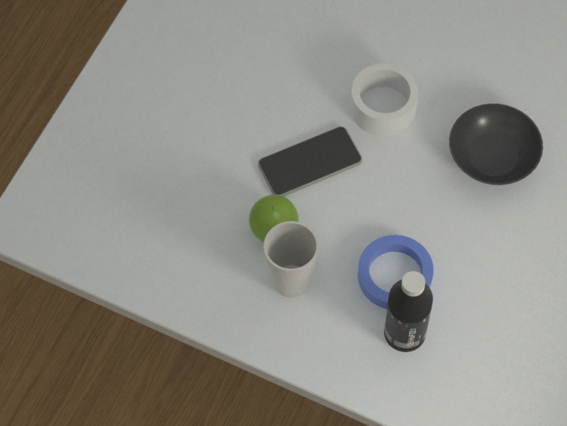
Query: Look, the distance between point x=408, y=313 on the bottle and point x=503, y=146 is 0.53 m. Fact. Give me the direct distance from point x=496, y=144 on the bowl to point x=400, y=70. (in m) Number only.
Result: 0.25
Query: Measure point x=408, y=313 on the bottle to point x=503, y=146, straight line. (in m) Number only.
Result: 0.53
